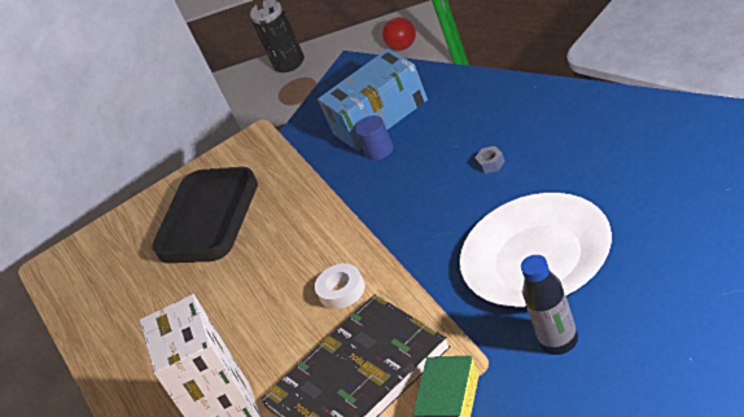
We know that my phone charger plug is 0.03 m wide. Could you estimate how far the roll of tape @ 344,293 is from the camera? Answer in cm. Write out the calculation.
Real span ≈ 5.9 cm
Edges: (319, 296), (361, 275)
Span in pixels = √((361 − 319)² + (296 − 275)²) = 47 px
Focal length ≈ 1340 px
Depth = focal length × real span ÷ span in pixels = 1340 × 5.9 ÷ 47 = 168.2 cm
